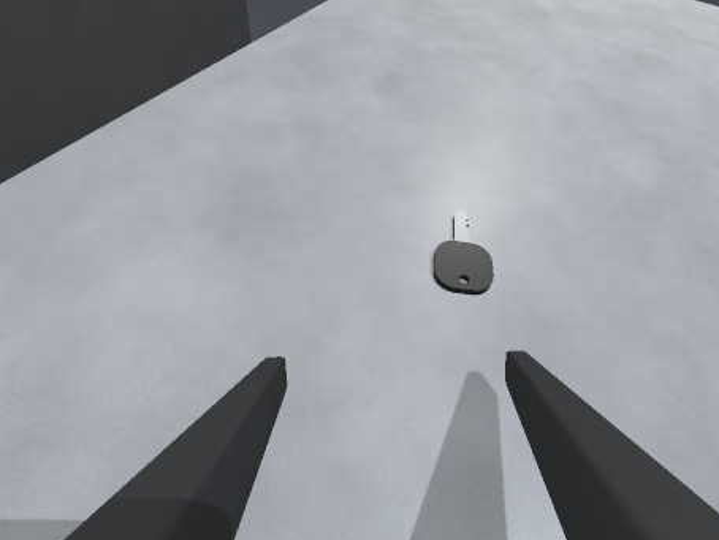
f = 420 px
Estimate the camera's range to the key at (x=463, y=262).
16.4 cm
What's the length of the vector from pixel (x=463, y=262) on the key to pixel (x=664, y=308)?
8.3 cm
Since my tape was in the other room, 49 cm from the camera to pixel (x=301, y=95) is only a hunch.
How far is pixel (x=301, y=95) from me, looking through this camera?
23.4 cm
